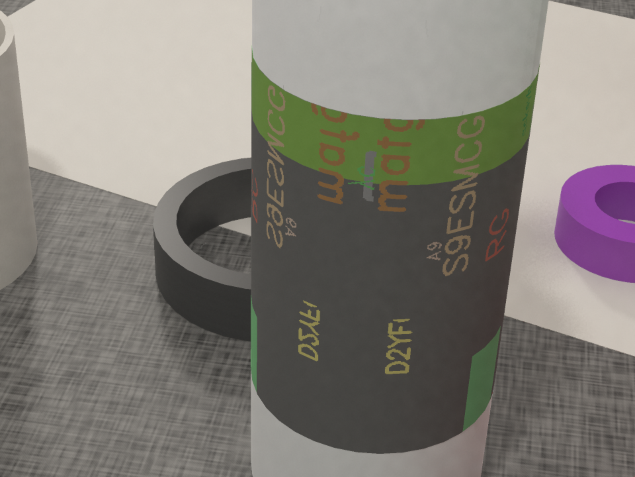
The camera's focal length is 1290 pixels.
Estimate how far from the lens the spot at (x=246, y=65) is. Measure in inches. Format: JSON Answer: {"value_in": 25.9}
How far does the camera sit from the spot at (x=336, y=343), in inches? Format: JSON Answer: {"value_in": 13.9}
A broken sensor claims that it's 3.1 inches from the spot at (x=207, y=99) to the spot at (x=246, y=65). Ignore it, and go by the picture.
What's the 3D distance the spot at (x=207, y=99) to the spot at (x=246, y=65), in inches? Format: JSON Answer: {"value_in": 1.6}
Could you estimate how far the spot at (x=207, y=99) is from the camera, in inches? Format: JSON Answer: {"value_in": 24.7}
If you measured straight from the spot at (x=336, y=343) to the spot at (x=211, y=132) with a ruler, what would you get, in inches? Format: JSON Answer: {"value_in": 10.5}
